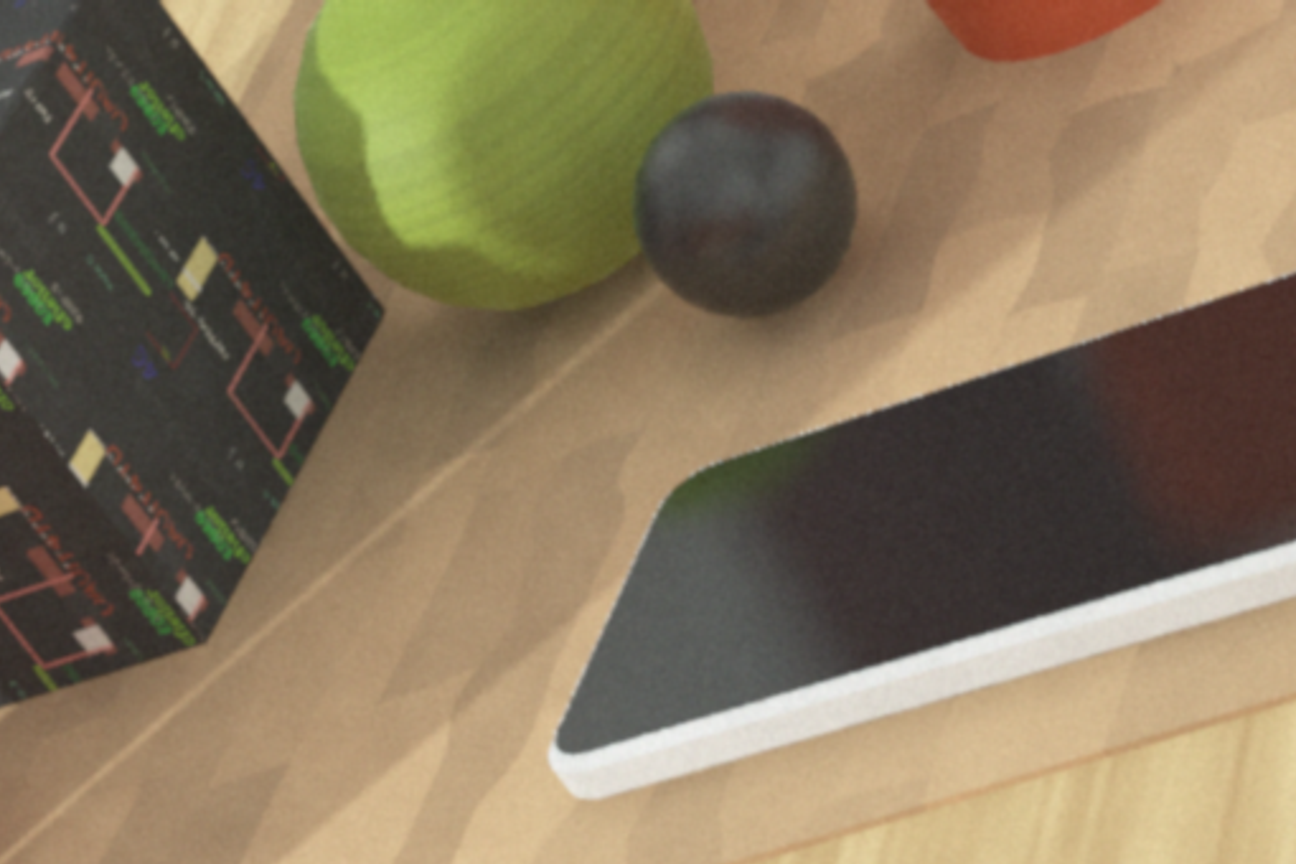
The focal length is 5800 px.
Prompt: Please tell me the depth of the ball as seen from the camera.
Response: 88 centimeters

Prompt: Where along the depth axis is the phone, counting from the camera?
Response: 79 centimeters

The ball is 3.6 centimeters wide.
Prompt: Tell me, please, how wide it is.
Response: 3.6 centimeters

